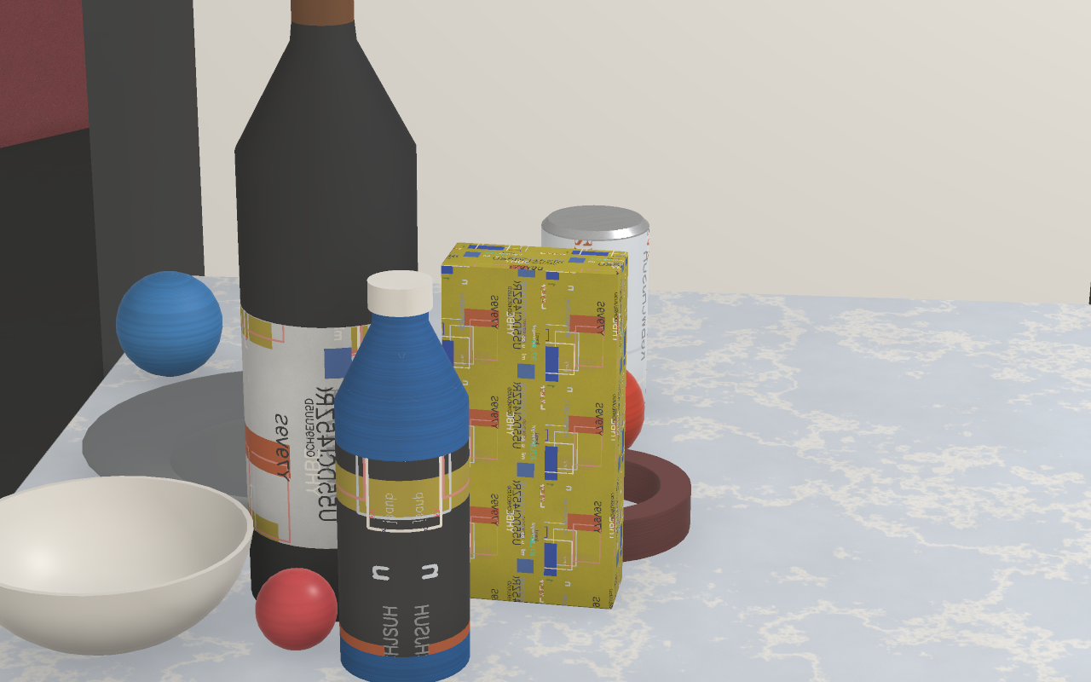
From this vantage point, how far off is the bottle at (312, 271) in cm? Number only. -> 109.5
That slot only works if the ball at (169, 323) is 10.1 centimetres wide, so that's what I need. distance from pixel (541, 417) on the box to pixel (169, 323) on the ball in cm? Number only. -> 39.4
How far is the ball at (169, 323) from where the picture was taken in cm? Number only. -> 145.5
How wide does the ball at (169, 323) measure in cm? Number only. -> 6.6
